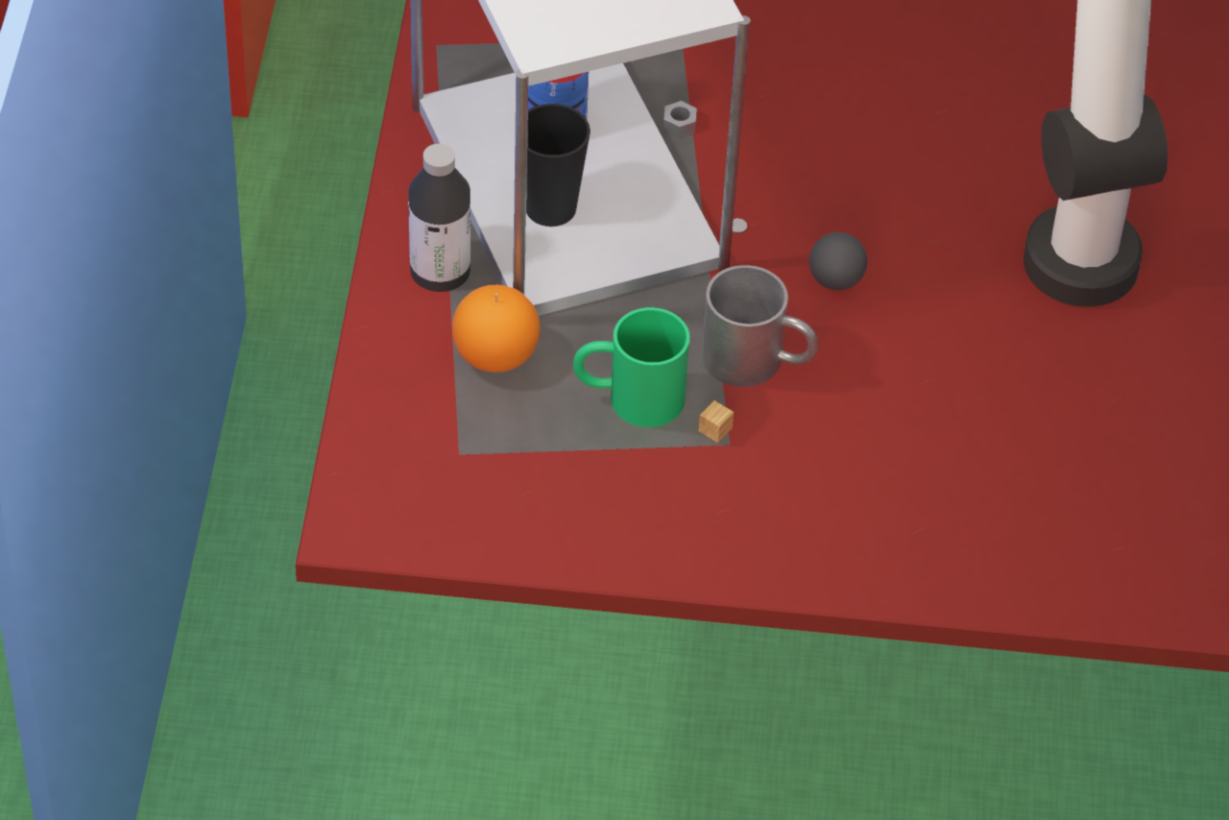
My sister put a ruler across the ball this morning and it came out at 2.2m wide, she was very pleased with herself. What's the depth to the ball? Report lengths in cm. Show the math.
2.2m can't be right, so I'll go by the picture.
True size ≈ 5.5 cm
Opposite edges: (809, 261), (866, 261)
Size in the image = 866 − 809 = 57 px
Focal length ≈ 3510 px
Distance = focal length × true size / size in the image = 3510 × 5.5 / 57 = 338.7 cm
